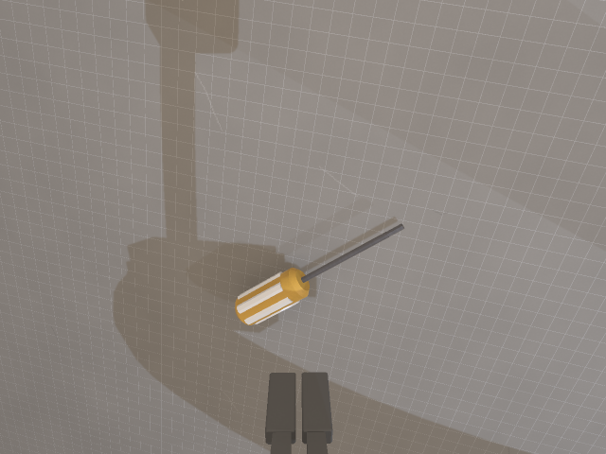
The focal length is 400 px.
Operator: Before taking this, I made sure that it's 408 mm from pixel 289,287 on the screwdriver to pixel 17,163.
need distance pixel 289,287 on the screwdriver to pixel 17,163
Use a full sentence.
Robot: A string stretched from pixel 289,287 on the screwdriver to pixel 17,163 would measure 408 mm.
